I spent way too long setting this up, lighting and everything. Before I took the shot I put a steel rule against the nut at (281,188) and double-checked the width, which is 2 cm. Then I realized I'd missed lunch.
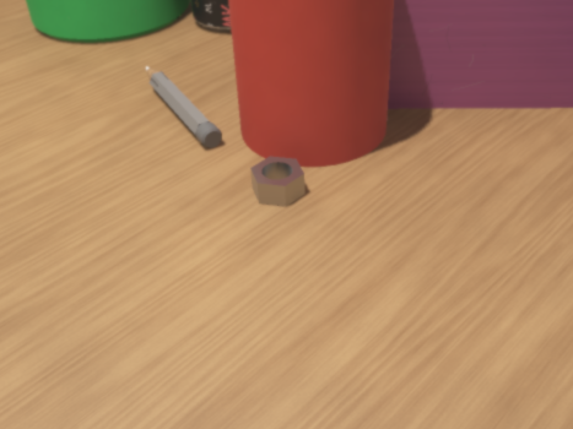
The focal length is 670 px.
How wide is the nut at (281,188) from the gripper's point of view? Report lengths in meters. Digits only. 0.02
